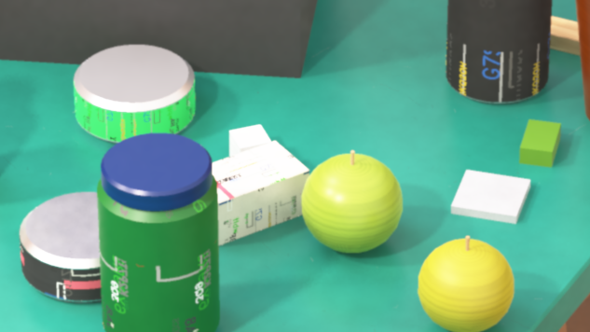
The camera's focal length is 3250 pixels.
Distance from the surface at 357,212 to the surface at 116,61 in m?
around 0.26 m
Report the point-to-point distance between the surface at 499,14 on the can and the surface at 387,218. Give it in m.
around 0.21 m
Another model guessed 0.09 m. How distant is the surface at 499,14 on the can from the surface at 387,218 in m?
around 0.21 m
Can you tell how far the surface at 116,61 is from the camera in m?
around 2.3 m
